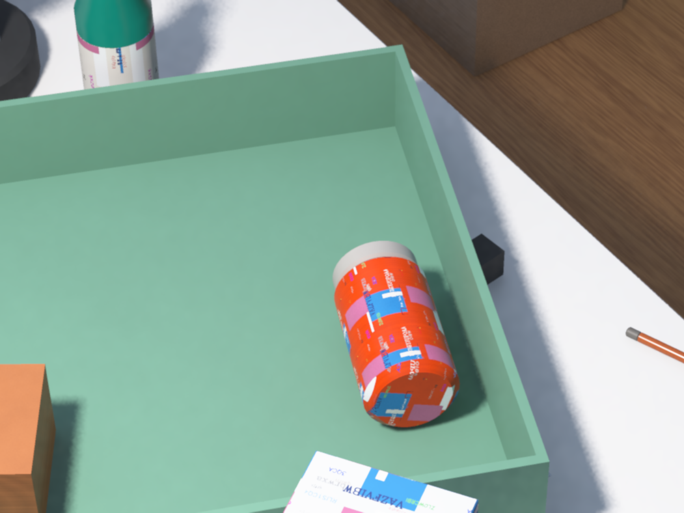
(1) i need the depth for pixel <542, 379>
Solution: 1.43 m
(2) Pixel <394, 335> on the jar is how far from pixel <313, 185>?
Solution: 0.22 m
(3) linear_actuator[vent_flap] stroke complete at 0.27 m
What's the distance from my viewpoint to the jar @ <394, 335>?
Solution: 1.37 m
